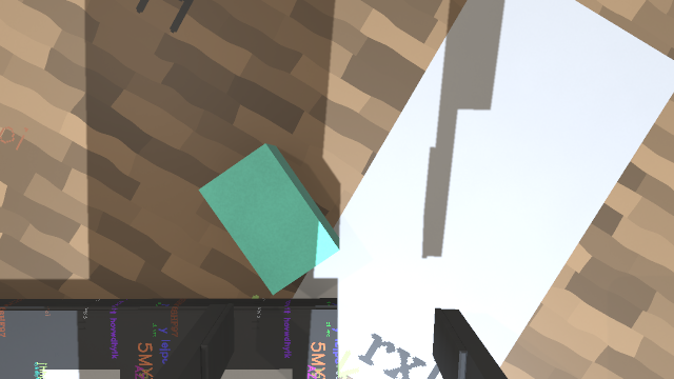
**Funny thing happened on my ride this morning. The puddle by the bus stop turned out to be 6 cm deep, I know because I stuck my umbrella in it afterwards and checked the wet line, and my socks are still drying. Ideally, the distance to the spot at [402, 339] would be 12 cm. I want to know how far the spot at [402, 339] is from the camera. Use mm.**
160 millimeters

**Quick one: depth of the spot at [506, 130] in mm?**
154 millimeters

